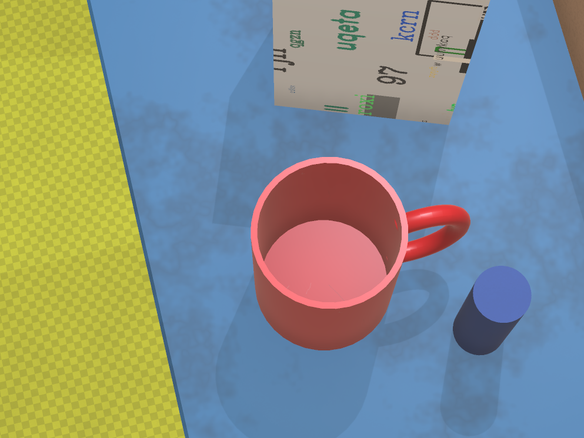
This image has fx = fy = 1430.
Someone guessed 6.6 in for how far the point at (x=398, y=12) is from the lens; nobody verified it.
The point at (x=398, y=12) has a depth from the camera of 25.4 in.
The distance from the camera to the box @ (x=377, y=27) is 26.1 in.
